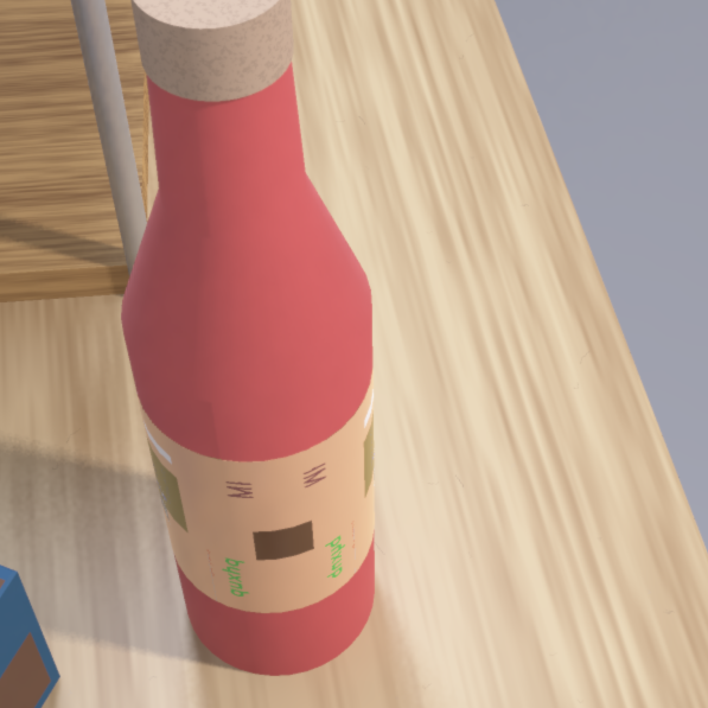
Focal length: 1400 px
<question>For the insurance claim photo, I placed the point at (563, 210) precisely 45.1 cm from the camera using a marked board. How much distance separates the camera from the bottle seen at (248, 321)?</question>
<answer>25.3 cm.</answer>
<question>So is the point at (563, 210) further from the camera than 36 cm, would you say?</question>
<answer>Yes.</answer>
